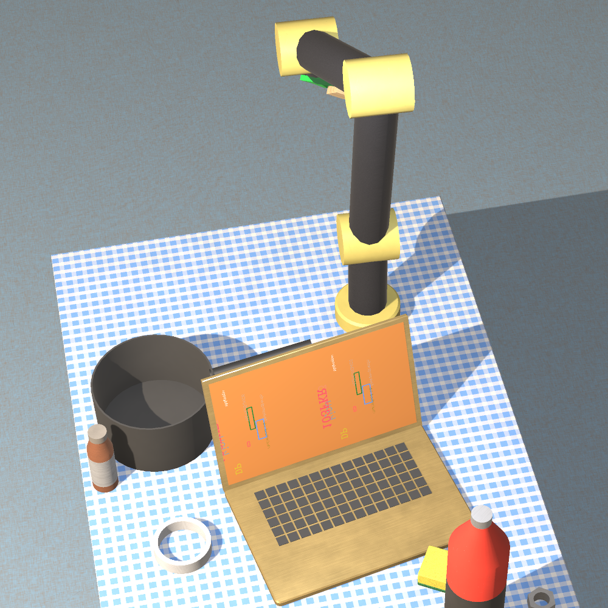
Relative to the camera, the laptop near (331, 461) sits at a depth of 308 cm.
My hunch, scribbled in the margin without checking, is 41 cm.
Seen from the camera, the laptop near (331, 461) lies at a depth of 308 cm.
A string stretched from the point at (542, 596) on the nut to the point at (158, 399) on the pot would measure 73 cm.
